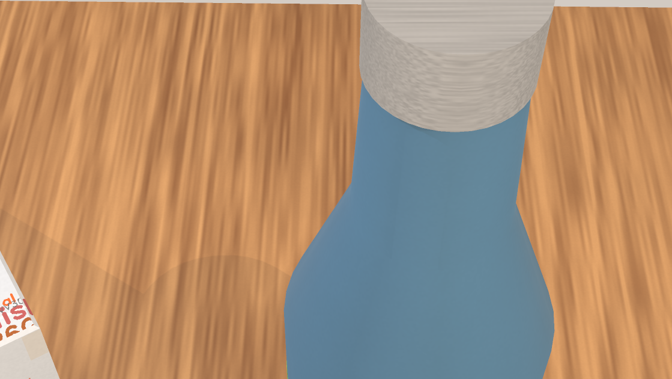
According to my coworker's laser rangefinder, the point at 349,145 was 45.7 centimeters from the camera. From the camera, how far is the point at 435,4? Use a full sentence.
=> The camera depth at the point at 435,4 is 16.8 centimeters.
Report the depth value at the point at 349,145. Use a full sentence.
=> The depth of the point at 349,145 is 45.7 centimeters.
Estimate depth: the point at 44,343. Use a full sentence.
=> Measured from the camera, the point at 44,343 is 22.1 centimeters away.
